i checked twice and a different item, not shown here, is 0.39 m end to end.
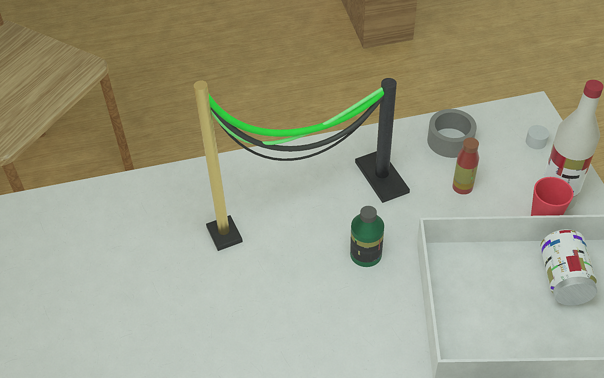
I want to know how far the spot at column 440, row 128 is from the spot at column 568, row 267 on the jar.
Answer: around 0.46 m
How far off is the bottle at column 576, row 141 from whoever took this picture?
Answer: around 1.47 m
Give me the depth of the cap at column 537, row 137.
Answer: around 1.7 m
